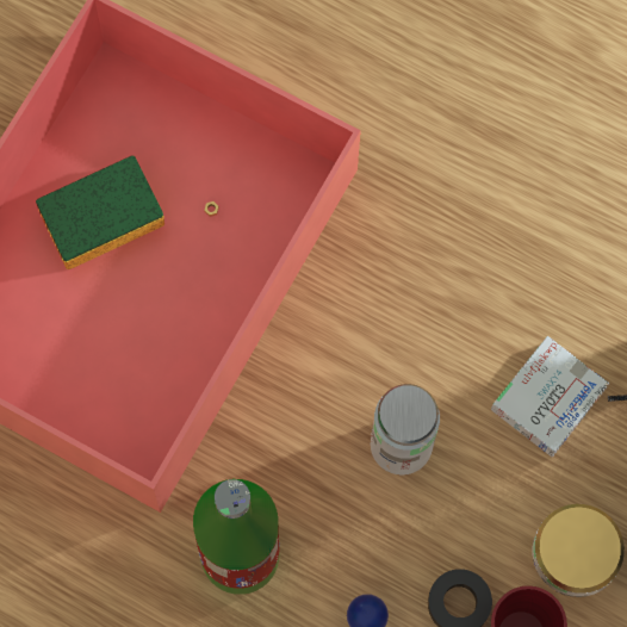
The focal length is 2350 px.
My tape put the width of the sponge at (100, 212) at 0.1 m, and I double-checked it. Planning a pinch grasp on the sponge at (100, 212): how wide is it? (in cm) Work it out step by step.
Physical size = 10.0 cm (given)
No estimate is needed, so the answer is 10.0 cm.
